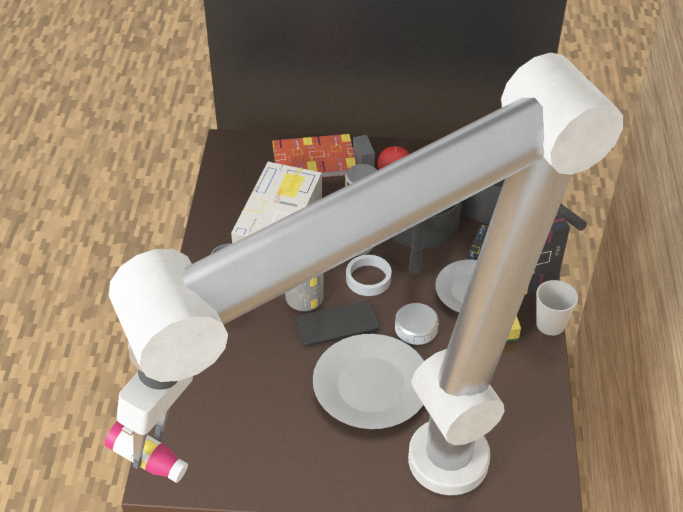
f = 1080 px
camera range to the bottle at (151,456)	1.5 metres
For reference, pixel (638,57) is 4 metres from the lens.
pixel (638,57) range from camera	4 metres
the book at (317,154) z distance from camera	2.5 metres
